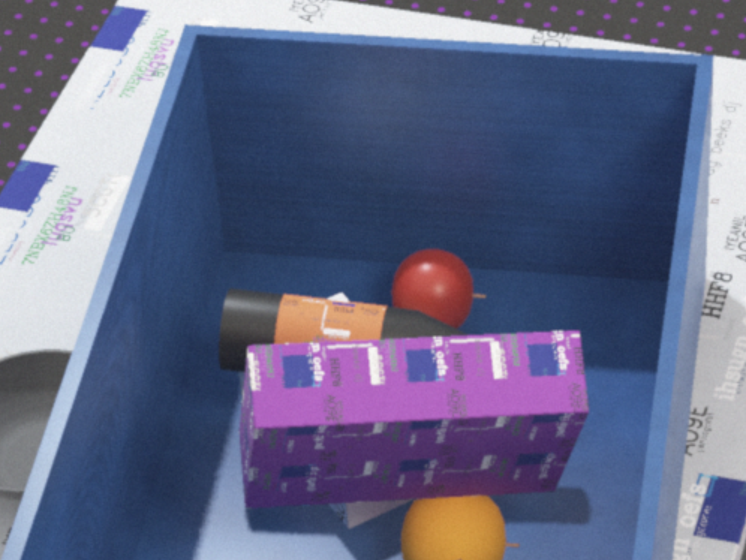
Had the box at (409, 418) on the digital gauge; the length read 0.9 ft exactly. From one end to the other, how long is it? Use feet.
The true length of the box at (409, 418), not its pixel size, is 0.9 ft.
